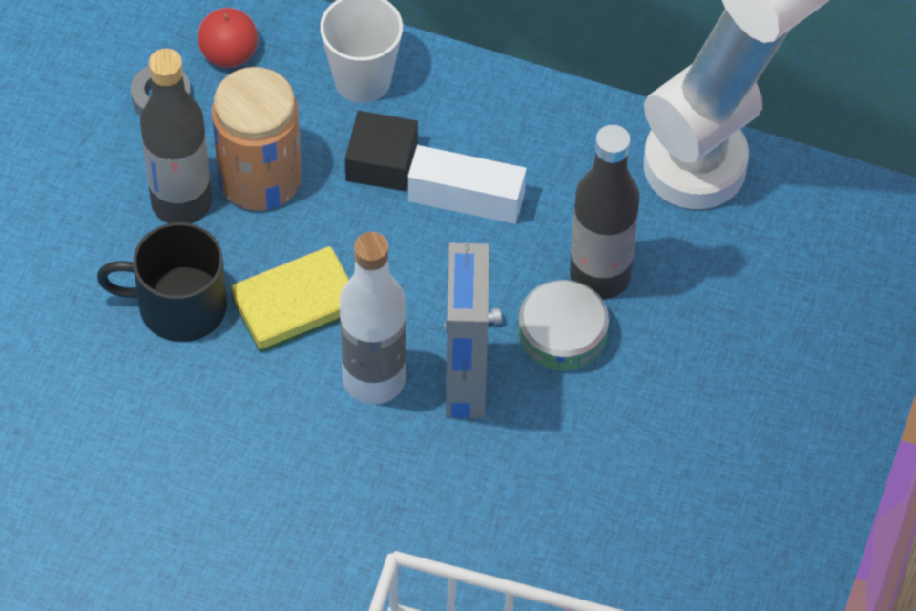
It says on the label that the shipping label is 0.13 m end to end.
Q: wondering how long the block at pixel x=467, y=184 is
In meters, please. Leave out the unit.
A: 0.11
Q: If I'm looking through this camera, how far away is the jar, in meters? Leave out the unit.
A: 2.98
